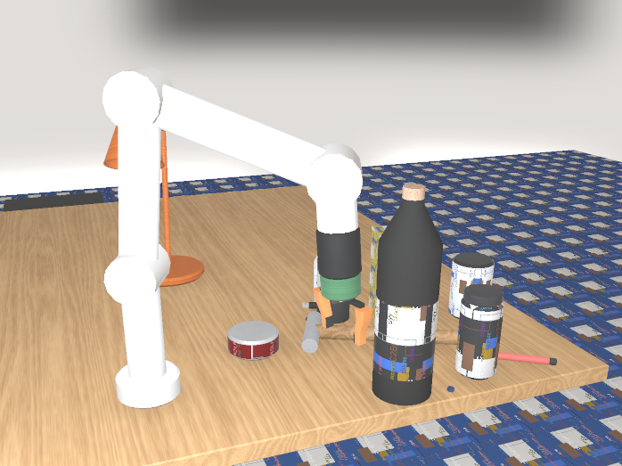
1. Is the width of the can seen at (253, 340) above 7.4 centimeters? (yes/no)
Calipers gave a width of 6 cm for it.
no
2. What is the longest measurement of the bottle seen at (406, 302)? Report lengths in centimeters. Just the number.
23.2
